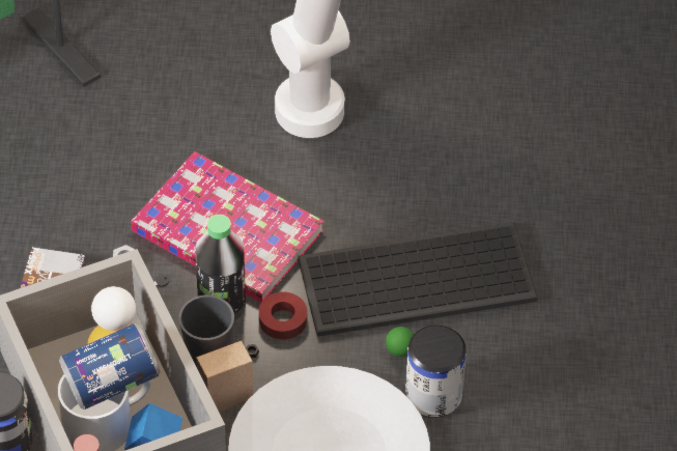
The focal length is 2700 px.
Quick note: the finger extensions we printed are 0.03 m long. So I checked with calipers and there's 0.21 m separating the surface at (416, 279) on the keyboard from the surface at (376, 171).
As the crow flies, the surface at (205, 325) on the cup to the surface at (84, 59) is 0.55 m.
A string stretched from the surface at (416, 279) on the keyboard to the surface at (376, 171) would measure 0.21 m.
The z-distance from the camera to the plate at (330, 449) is 3.53 m.
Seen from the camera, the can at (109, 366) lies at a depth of 3.42 m.
